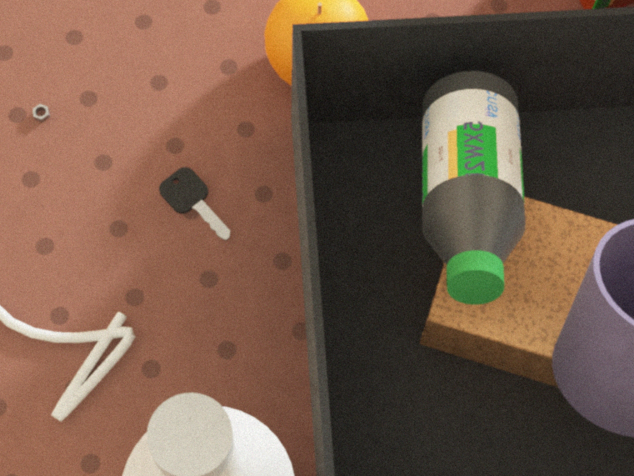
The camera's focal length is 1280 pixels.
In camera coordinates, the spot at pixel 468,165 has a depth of 689 mm.
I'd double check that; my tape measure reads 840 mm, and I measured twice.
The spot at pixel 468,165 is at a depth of 840 mm.
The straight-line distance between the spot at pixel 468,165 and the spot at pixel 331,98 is 163 mm.
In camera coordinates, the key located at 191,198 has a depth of 976 mm.
